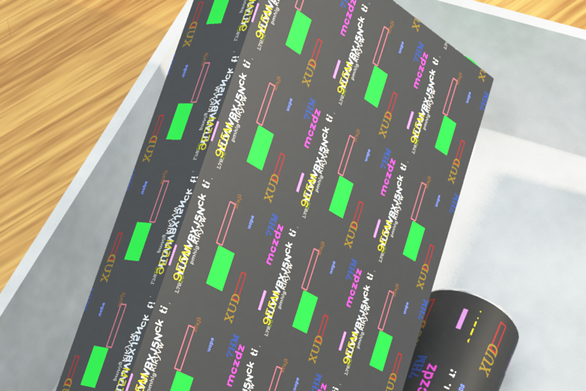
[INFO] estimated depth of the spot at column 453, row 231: 1.024 meters.
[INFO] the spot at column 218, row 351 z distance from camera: 0.746 meters.
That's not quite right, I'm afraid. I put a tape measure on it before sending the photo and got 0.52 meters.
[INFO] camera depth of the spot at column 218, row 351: 0.52 meters.
